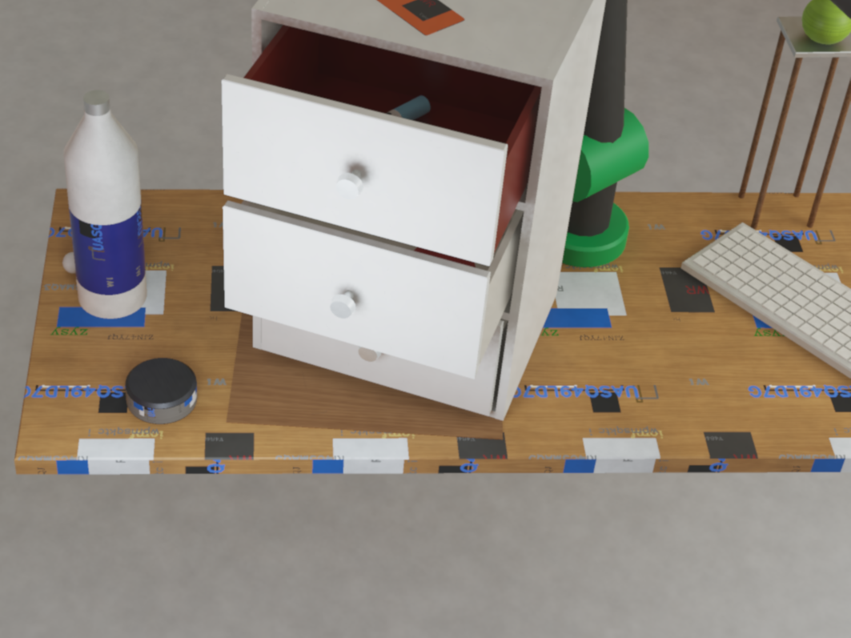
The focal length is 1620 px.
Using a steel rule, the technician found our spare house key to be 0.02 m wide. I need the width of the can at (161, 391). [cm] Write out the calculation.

Distance from the camera: about 191.7 cm
Opposite edges: (126, 391), (196, 391)
Span in pixels = 196 - 126 = 70 px
Real span = distance from the camera * span in pixels / focal length = 191.7 * 70 / 1620 = 8.3 cm
